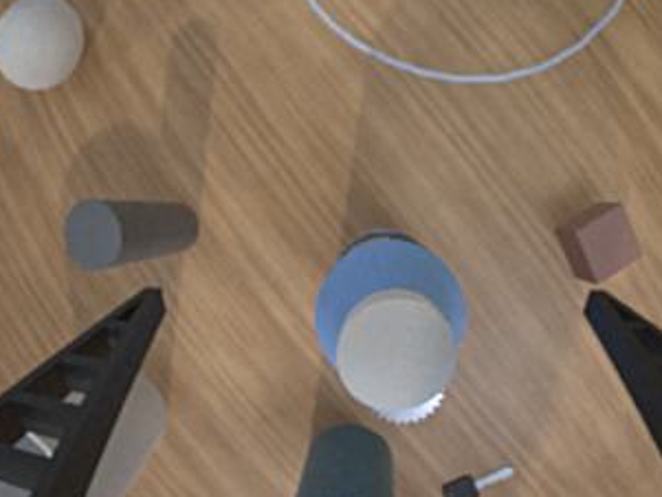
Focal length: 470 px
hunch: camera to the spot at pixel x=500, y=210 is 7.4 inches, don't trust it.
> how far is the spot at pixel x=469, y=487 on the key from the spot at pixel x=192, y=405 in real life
6.8 inches
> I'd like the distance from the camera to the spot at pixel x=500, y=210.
9.6 inches
